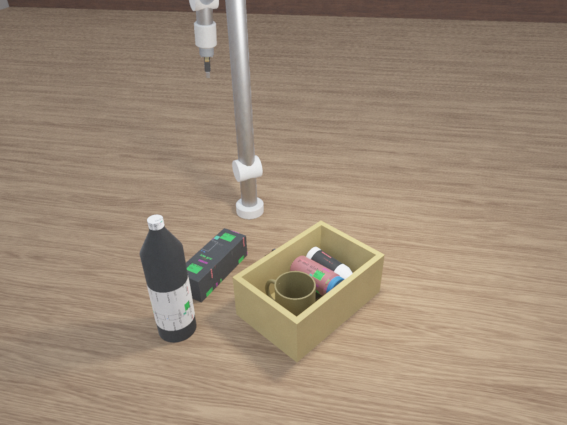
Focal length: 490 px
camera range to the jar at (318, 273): 113.7 centimeters
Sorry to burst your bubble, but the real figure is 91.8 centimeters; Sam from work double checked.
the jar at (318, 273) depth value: 91.8 centimeters
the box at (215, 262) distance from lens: 97.7 centimeters
